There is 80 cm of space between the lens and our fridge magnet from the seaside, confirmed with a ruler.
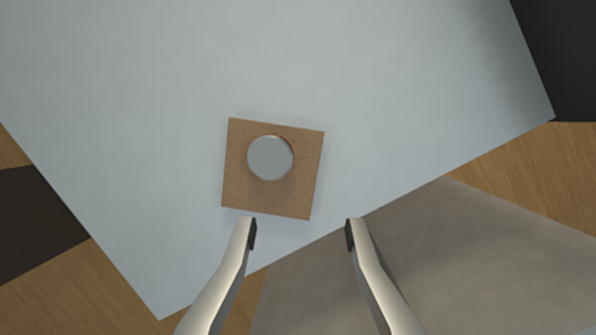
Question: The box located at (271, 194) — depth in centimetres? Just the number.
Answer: 47.6

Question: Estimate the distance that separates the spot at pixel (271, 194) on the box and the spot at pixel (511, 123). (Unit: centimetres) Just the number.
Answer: 48.6

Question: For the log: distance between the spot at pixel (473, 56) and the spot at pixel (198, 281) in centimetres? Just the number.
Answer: 74.7

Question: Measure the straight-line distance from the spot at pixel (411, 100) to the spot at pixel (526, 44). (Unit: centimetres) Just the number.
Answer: 21.7

